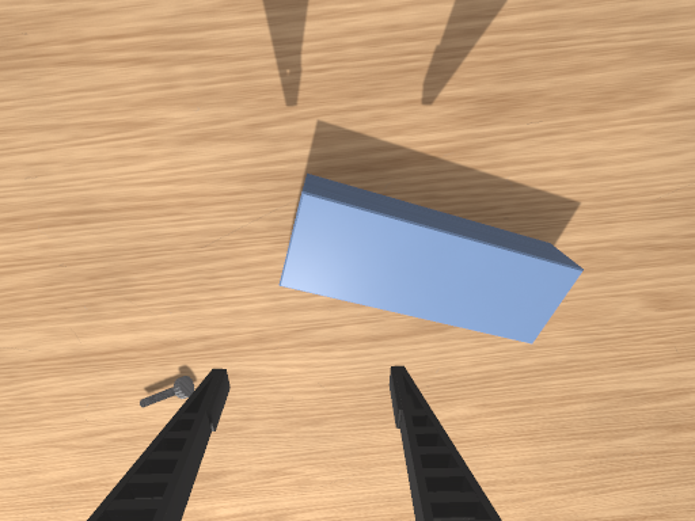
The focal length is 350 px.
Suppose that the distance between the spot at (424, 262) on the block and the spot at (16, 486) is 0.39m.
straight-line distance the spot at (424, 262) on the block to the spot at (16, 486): 0.39m
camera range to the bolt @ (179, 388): 0.234m
